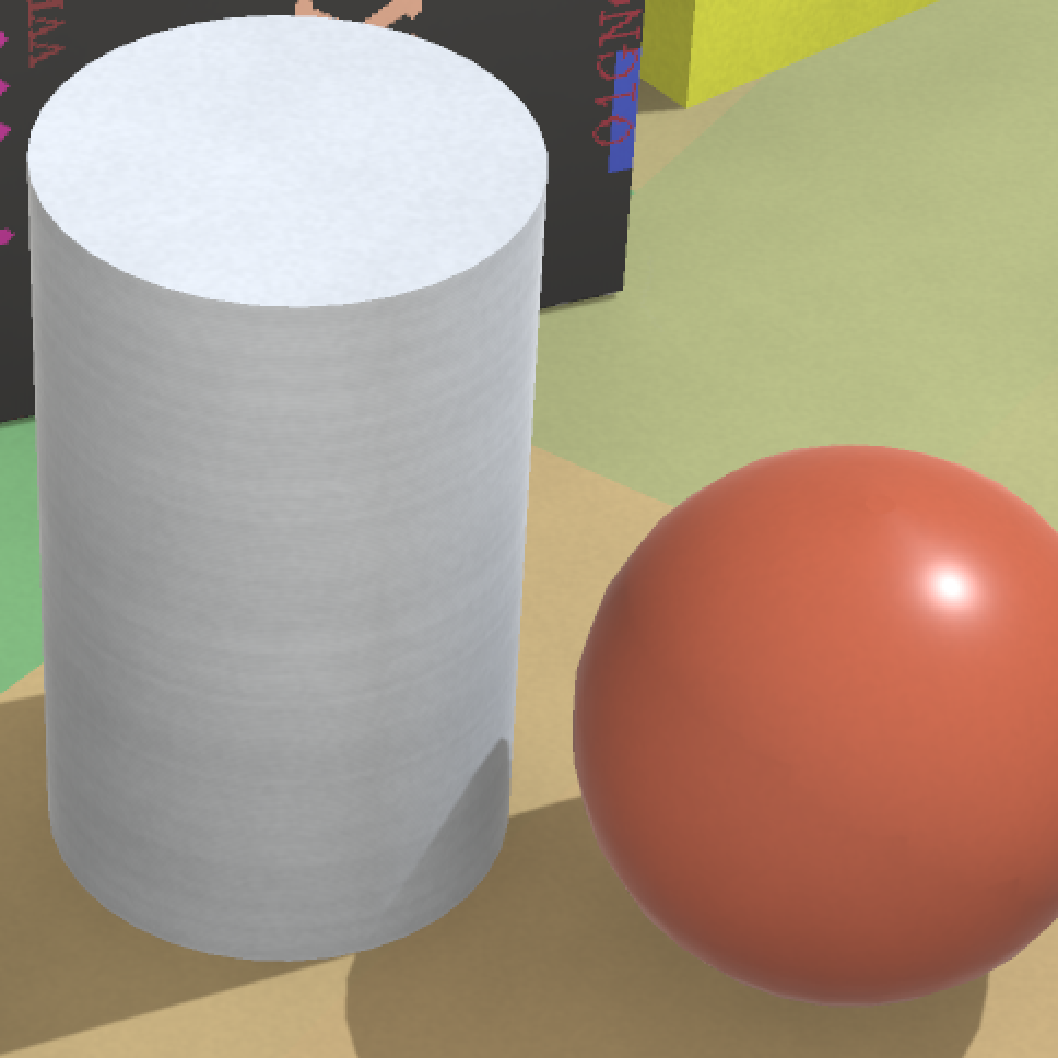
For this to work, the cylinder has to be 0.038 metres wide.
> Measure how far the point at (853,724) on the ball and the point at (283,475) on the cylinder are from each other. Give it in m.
~0.044 metres
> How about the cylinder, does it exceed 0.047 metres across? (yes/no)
no
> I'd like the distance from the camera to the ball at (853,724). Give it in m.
0.311 metres from the camera.
